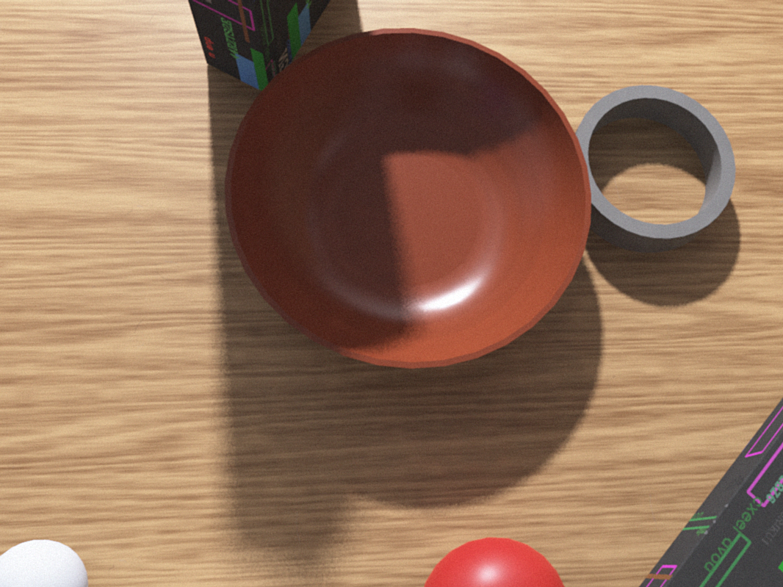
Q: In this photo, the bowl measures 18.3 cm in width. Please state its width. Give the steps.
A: Physical size = 18.3 cm (given)
There's nothing to calculate: the width is 18.3 cm.
